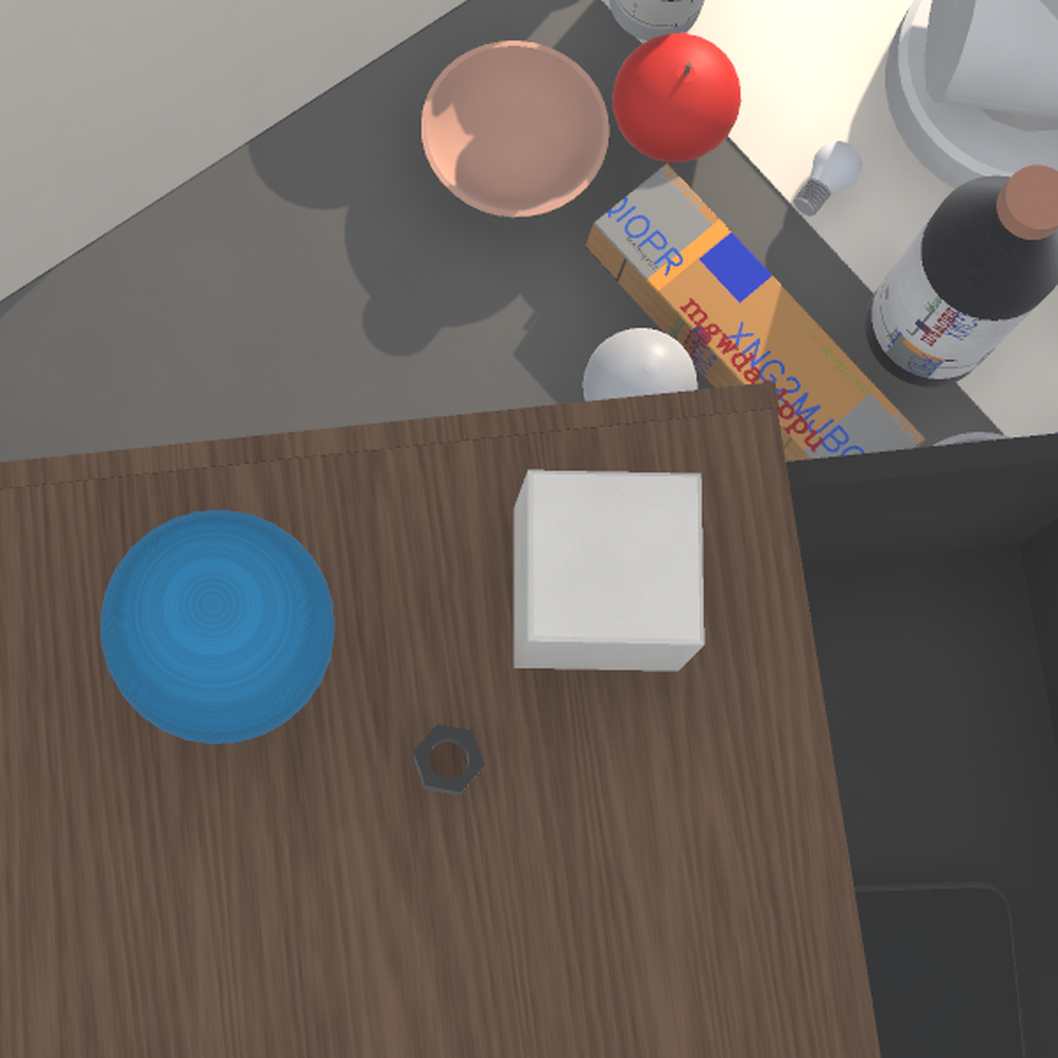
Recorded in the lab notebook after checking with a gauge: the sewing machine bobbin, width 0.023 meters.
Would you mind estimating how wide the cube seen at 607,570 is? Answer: I'd say 0.047 meters.
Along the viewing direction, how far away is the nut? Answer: I'd estimate 0.558 meters.
